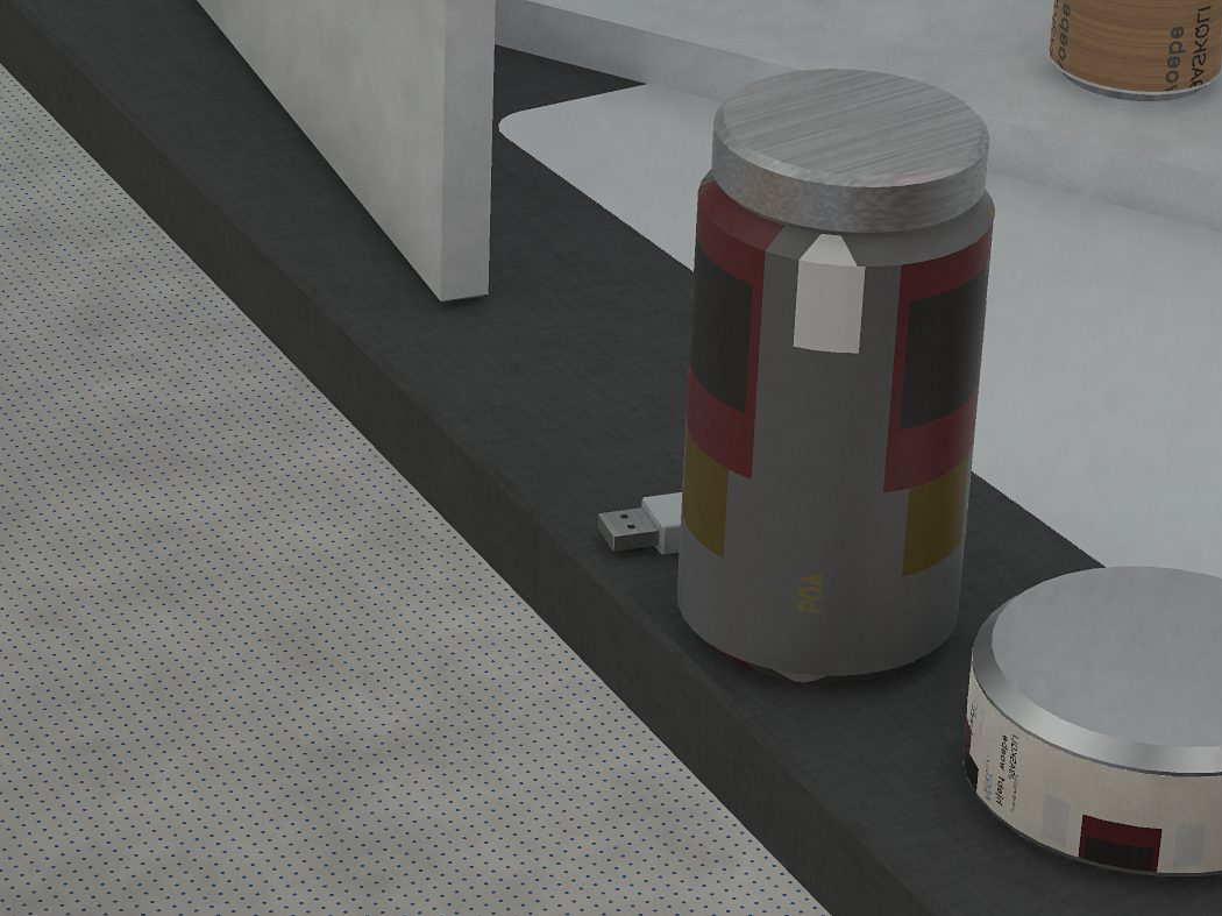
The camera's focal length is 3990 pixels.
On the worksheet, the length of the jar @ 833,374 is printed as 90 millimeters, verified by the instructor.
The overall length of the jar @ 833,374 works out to 90 millimeters.
